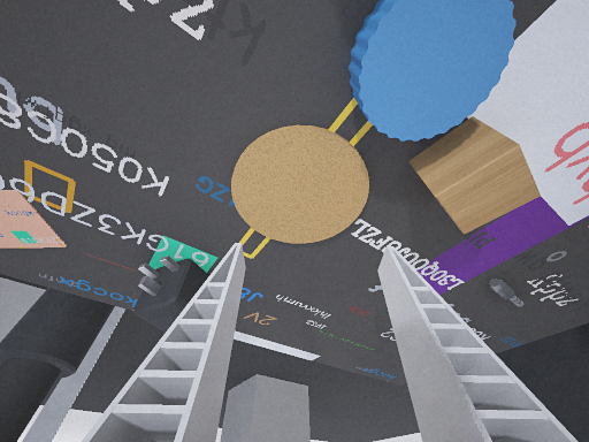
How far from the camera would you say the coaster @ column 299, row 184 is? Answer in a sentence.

The camera is 0.155 m from the coaster @ column 299, row 184.

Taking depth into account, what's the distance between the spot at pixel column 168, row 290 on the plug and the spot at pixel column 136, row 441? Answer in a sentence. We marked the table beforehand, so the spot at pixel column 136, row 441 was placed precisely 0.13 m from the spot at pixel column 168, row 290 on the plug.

I'll go with the given 0.13 m.

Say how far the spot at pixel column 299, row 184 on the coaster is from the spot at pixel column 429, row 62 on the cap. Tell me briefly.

Straight line: 0.088 m.

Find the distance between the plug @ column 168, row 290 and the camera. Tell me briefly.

0.185 m from the camera.

